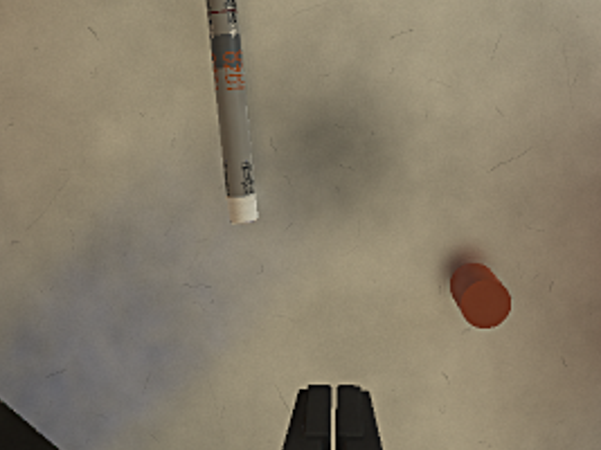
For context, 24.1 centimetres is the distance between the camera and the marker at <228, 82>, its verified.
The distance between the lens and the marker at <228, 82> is 24.1 centimetres.
